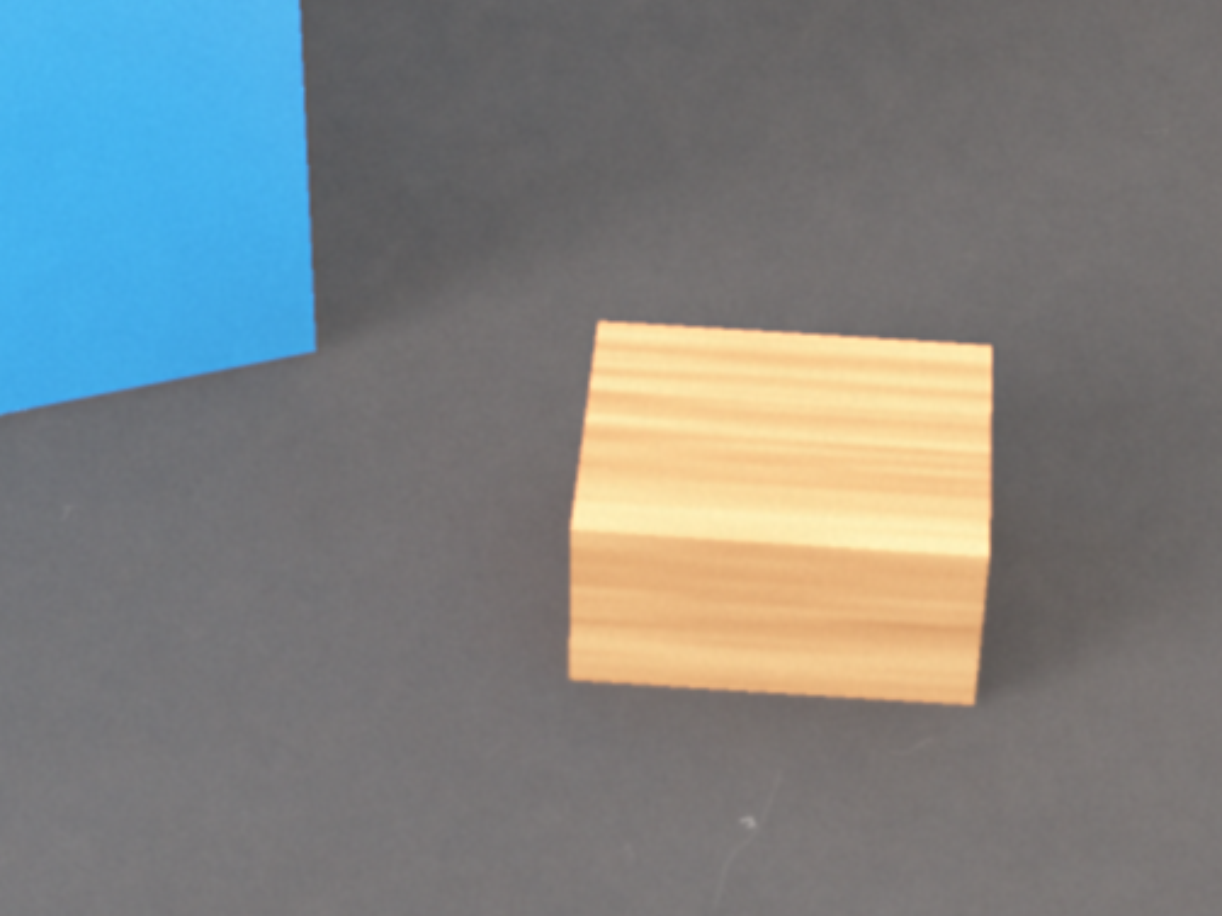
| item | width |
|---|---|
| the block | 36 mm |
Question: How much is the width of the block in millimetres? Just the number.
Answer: 36

